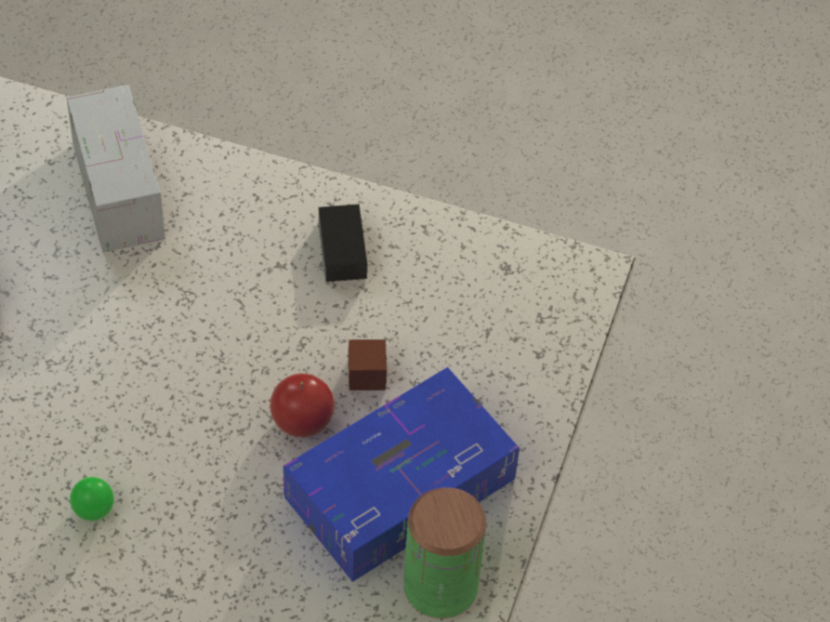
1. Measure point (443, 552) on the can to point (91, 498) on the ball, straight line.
1.1ft
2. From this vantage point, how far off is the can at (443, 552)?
6ft
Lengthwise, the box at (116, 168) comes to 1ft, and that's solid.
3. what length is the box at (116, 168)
1ft
